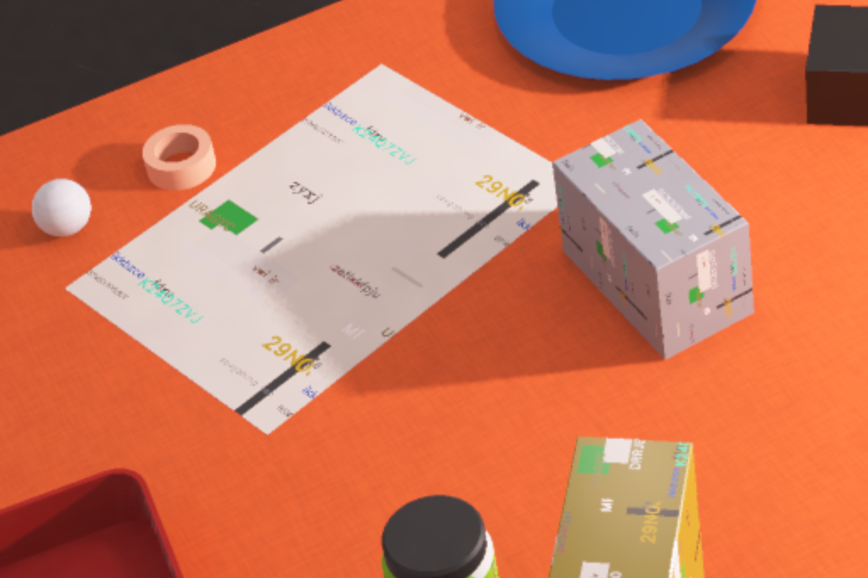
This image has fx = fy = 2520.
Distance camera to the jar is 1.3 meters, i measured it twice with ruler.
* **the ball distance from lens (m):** 1.66
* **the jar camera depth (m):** 1.3
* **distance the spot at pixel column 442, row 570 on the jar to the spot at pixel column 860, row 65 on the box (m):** 0.53
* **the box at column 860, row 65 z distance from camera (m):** 1.68
